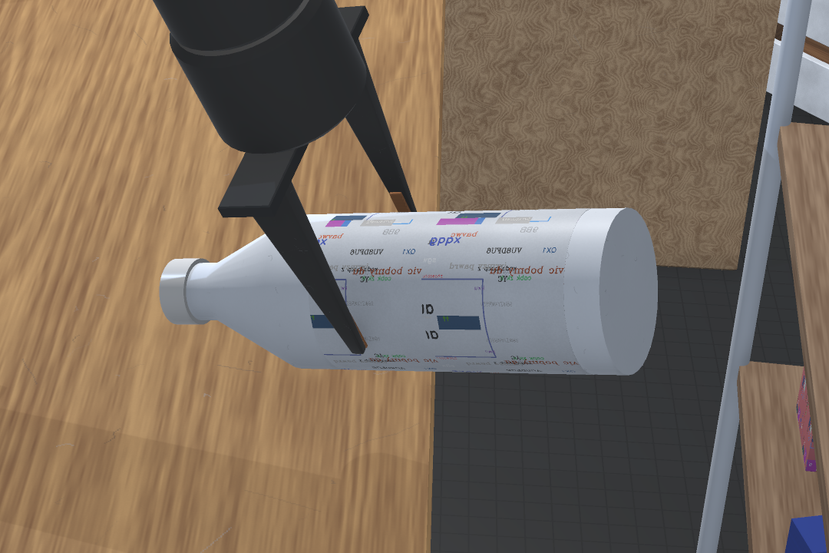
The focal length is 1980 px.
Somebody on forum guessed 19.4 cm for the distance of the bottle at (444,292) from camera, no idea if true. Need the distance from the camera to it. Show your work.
Actual size ~ 6.6 cm
Edge pixels: (408, 212), (408, 370)
Size in the image = 370 - 212 = 158 px
Depth = focal length * actual size / size in the image = 1980 * 6.6 / 158 = 82.7 cm
